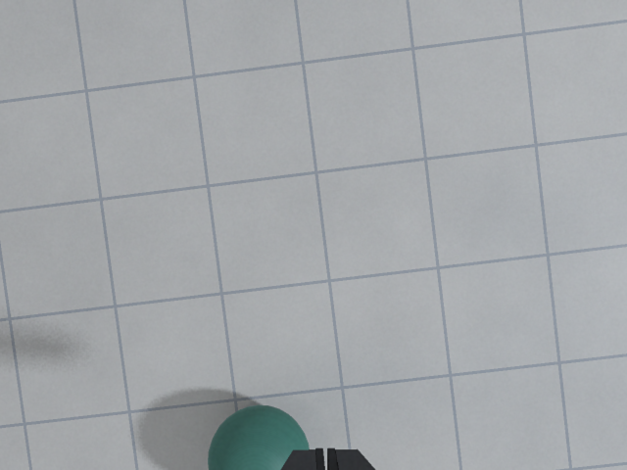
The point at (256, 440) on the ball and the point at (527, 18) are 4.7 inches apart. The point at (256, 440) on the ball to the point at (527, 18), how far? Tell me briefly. It comes to 4.7 inches.
